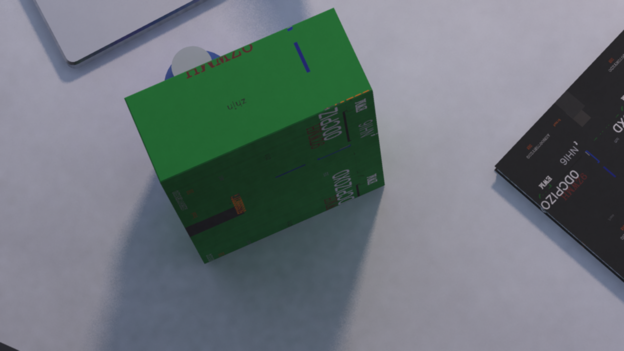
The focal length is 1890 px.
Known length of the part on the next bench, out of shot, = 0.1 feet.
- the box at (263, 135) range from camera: 4.1 feet
